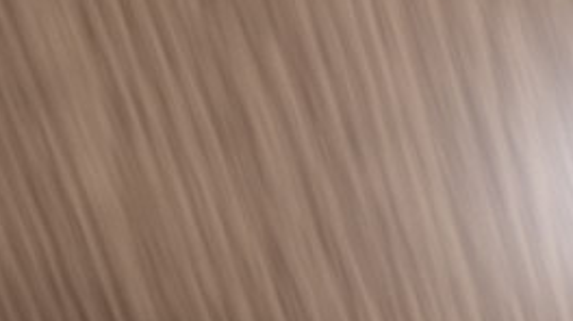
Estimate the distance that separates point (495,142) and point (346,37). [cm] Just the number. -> 3.6
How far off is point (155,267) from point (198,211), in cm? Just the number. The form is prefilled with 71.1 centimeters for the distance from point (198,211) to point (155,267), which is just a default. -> 1.5
